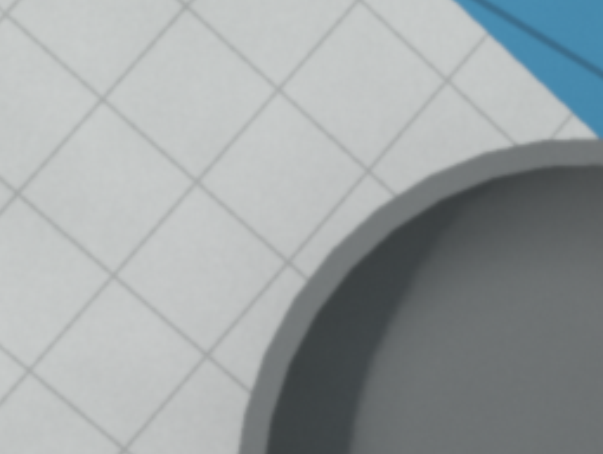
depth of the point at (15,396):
14.3 centimeters
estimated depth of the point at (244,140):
14.4 centimeters
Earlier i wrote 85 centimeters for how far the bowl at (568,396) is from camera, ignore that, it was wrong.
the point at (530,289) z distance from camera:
14.8 centimeters
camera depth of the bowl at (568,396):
15 centimeters
